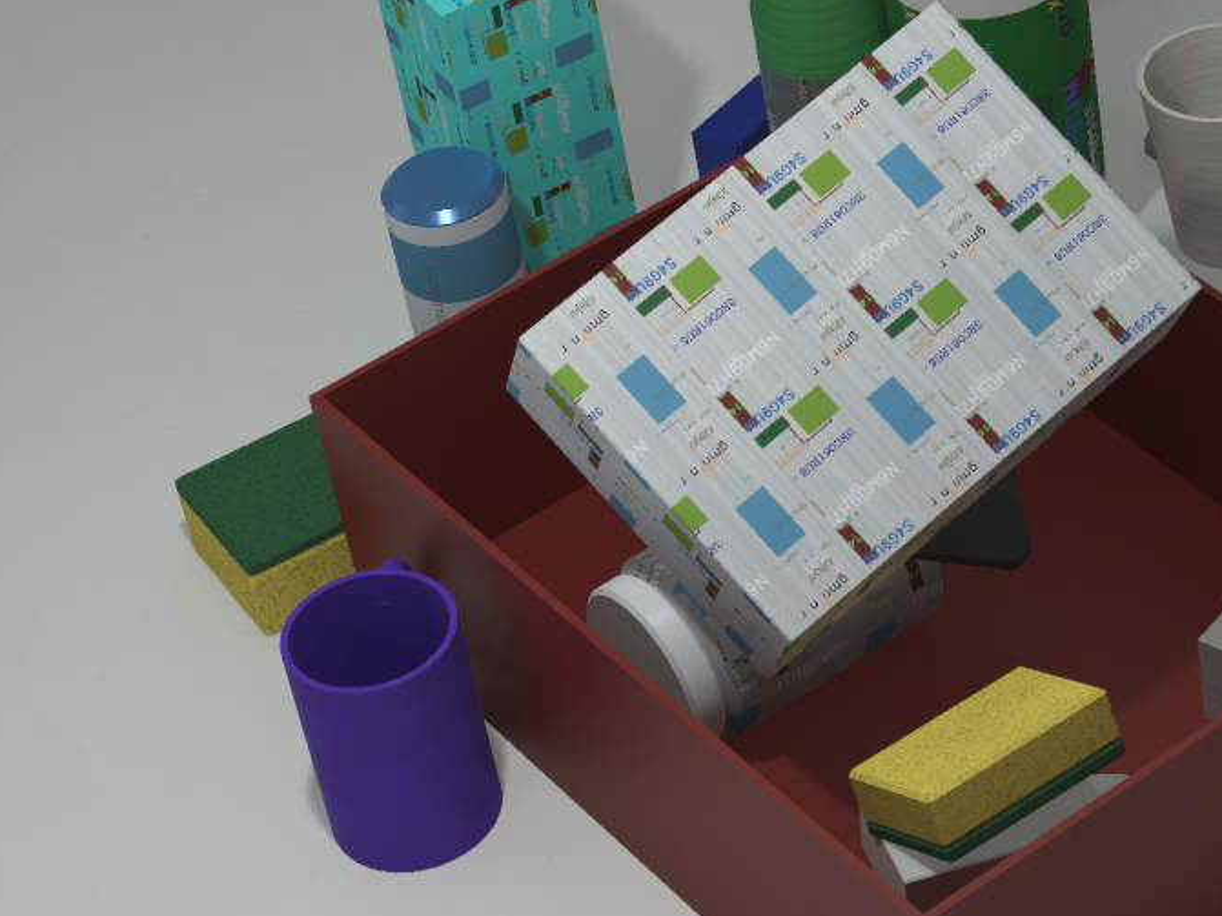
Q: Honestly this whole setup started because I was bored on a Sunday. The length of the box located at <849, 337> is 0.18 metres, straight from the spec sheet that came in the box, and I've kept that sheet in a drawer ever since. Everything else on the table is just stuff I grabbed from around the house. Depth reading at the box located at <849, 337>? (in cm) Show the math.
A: Physical size = 18.0 cm (from the question)
Opposite edges: (629, 521), (1068, 141)
Apparent size = sqrt((1068 - 629)^2 + (521 - 141)^2) = 581 px
Focal length: about 4180 px
Depth = focal length * physical size / apparent size = 4180 * 18.0 / 581 = 129.5 cm
